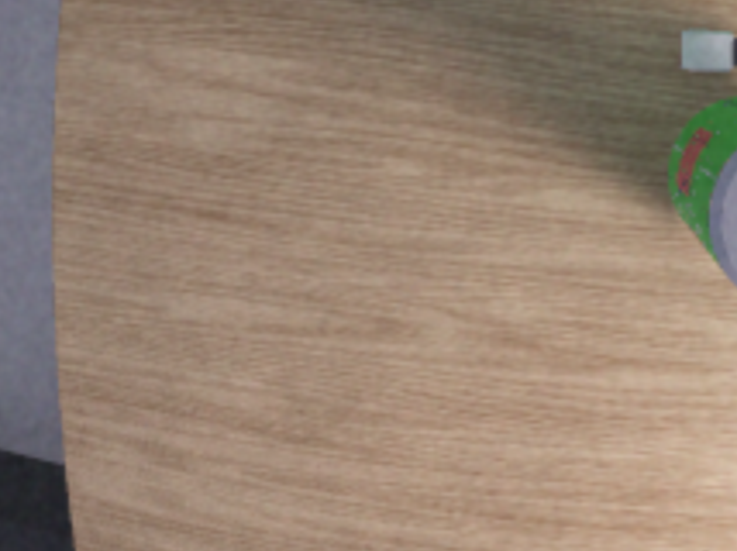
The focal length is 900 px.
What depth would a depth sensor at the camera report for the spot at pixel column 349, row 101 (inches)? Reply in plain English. It's about 17 inches away.
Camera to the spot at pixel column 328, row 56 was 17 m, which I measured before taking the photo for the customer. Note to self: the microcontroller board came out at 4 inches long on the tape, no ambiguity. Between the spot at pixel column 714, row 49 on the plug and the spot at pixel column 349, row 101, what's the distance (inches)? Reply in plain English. The distance is about 7 inches.
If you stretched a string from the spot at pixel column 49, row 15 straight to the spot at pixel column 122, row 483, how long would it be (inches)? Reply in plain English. I get 45 inches.
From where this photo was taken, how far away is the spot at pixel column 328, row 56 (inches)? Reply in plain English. It looks closer to 17 inches, so I'd double-check that 17 m.
